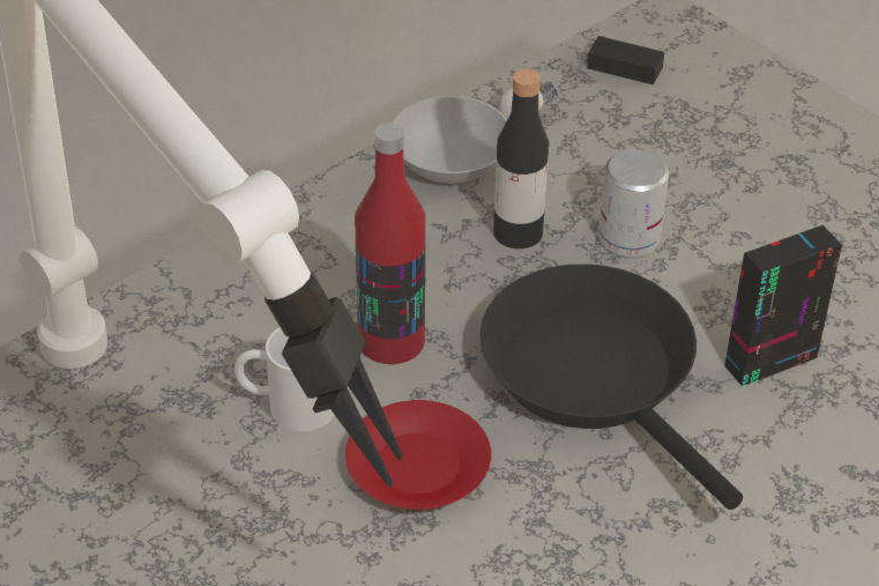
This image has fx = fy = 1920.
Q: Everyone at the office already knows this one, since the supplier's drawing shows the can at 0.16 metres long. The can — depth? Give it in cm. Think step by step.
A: Physical size ≈ 16.0 cm (your figure)
Opposite edges: (626, 255), (639, 150)
Apparent size = √((639 - 626)² + (255 - 150)²) = 106 px
Depth = focal length · physical size / apparent size = 1920 · 16.0 / 106 = 289.8 cm
